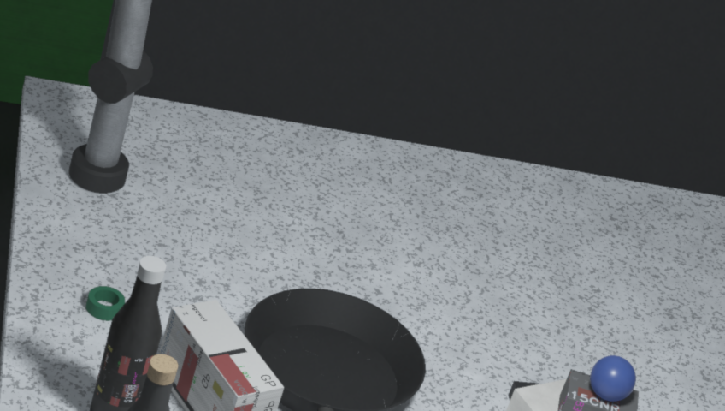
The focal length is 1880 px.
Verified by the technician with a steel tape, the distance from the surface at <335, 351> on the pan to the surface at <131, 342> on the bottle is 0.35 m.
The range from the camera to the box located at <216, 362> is 2.02 m.
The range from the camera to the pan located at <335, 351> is 2.23 m.
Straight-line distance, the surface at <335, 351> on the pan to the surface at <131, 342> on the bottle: 0.35 m.
